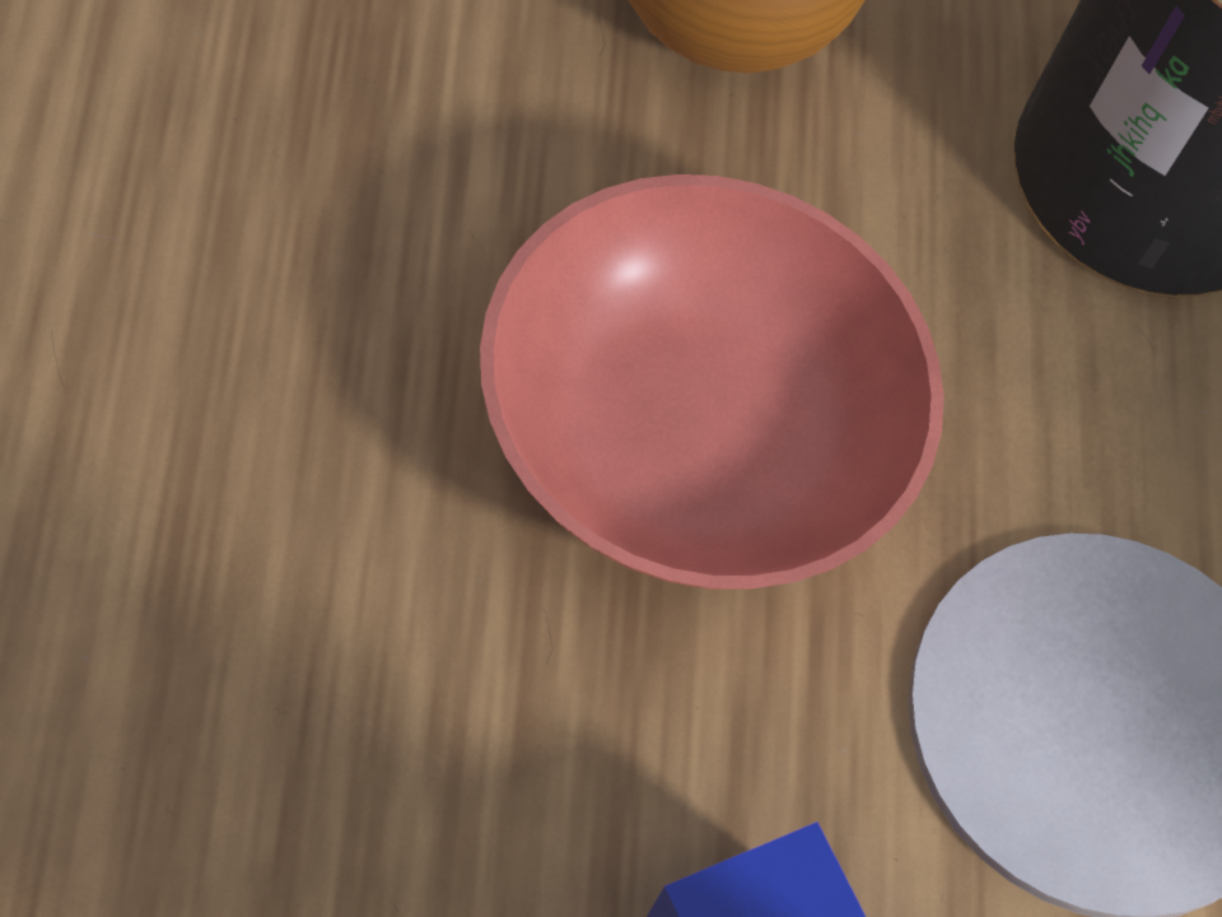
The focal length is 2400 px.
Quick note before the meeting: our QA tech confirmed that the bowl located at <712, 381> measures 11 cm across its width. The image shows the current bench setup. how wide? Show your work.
Real span = 11.0 cm (as stated)
No estimate is needed, so the answer is 11.0 cm.
